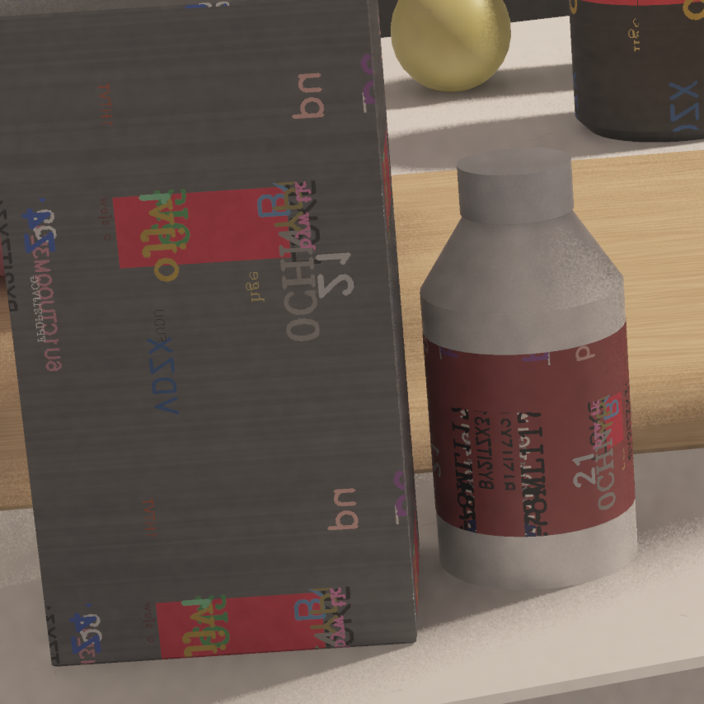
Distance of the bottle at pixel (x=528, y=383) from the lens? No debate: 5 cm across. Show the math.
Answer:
Actual span ~ 5.0 cm (given)
Edge pixels: (425, 375), (628, 362)
Span in pixels = sqrt((628 - 425)**2 + (375 - 362)**2) = 203 px
Focal length ~ 2850 px
Distance = focal length * actual span / span in pixels = 2850 * 5.0 / 203 = 70.2 cm
